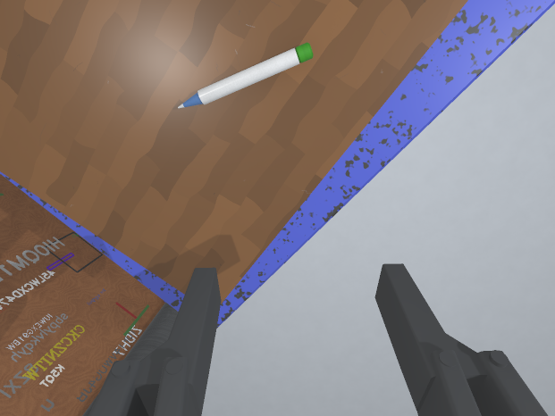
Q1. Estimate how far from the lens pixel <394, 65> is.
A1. Pixel <394, 65> sits about 18.5 cm away.

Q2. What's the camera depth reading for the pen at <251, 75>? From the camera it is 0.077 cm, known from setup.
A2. Roughly 18.5 cm. The 0.077 cm figure must have the wrong number or unit.

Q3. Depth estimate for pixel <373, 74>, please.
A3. Roughly 18.8 cm.

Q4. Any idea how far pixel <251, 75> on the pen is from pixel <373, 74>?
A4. I get 7.3 cm.

